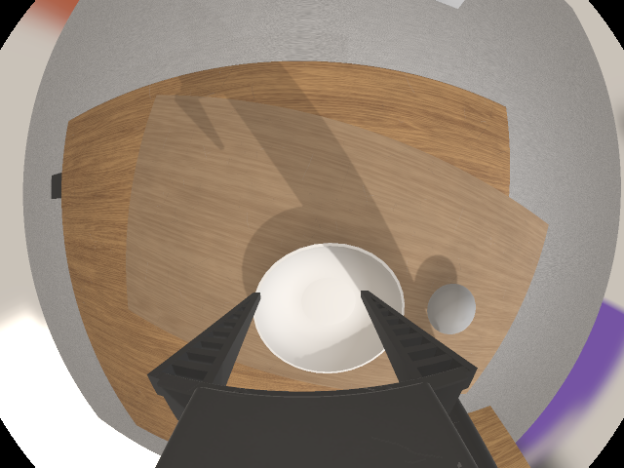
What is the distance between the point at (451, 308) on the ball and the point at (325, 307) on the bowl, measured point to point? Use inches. approx. 6.2 in
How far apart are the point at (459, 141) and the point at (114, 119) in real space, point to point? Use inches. approx. 21.5 in
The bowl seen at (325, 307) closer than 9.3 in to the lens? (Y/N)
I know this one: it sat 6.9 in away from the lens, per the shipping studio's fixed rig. Y
